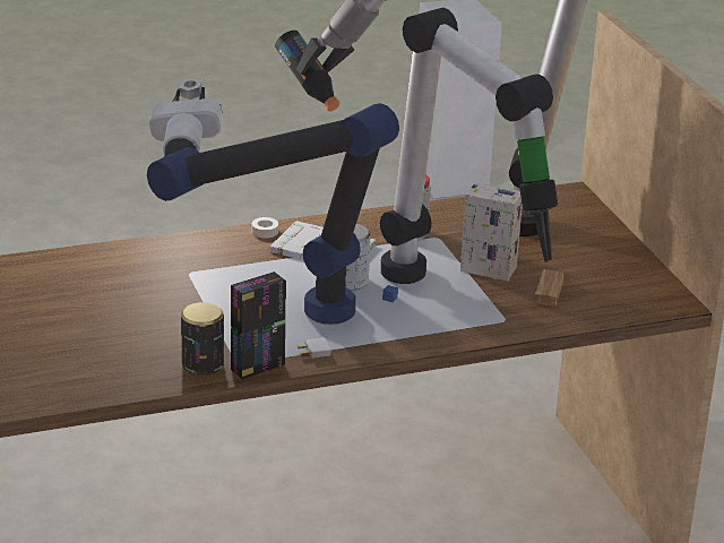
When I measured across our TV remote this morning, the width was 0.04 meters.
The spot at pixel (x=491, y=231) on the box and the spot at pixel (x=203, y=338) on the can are 0.65 meters apart.
